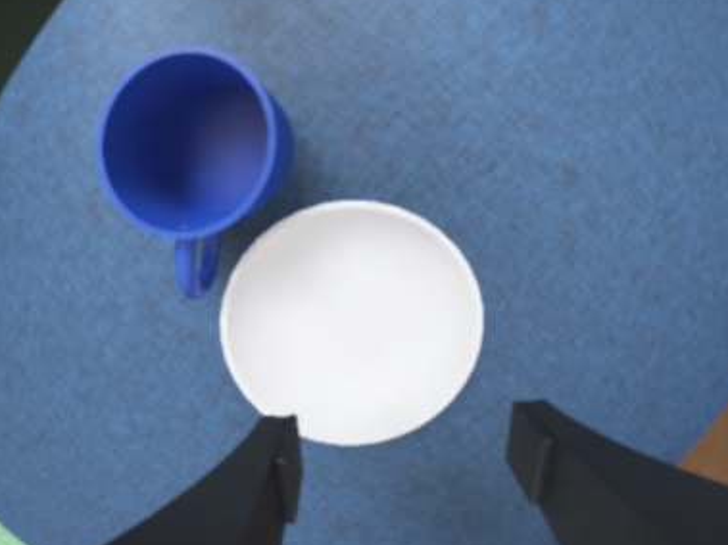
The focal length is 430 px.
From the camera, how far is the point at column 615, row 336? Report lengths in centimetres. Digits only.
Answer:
28.8
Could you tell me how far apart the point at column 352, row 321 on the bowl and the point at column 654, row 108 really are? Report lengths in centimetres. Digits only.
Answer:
26.4
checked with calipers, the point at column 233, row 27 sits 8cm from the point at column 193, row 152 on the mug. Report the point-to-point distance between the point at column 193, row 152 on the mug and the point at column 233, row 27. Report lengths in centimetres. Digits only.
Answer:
8
